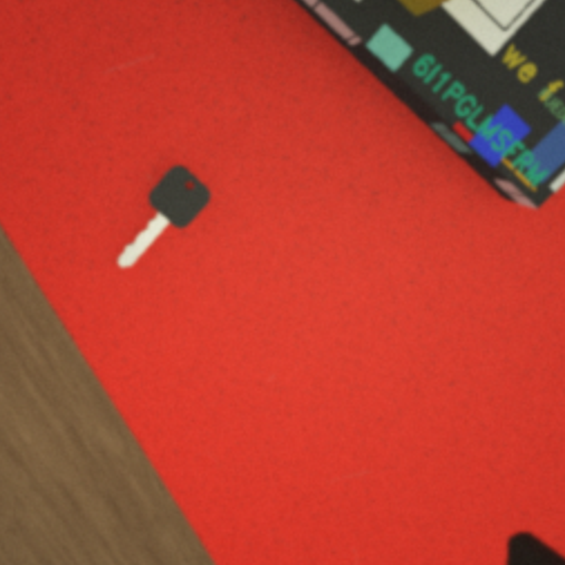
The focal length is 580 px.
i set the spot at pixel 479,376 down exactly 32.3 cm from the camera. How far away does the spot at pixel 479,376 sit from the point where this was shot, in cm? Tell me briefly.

The range from the camera to the spot at pixel 479,376 is 32.3 cm.

